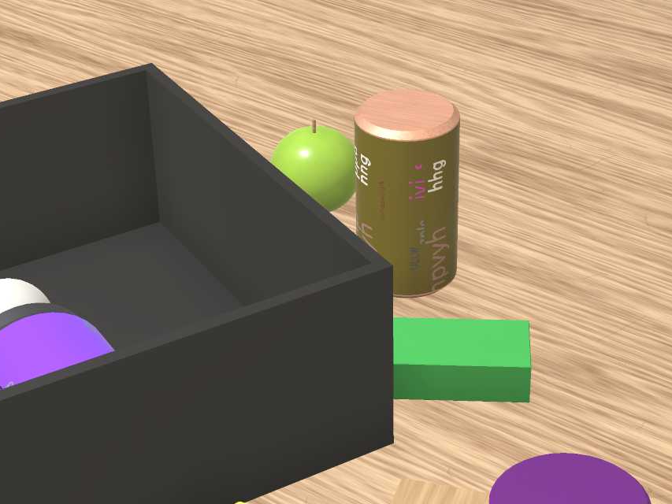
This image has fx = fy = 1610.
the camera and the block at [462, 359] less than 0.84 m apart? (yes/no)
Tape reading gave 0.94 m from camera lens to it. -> no
